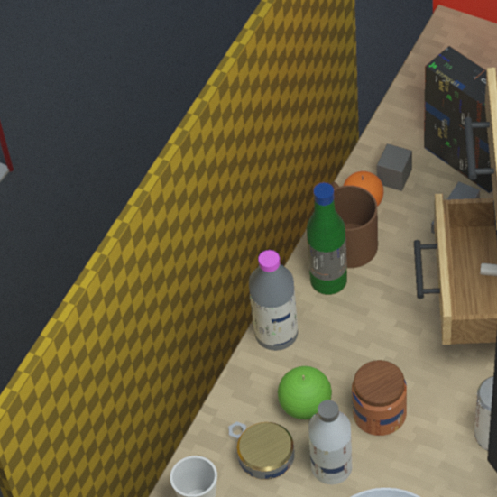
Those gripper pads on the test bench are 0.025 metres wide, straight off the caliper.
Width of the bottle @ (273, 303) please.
It measures about 0.07 metres.

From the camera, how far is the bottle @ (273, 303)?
Its depth is about 2.85 metres.

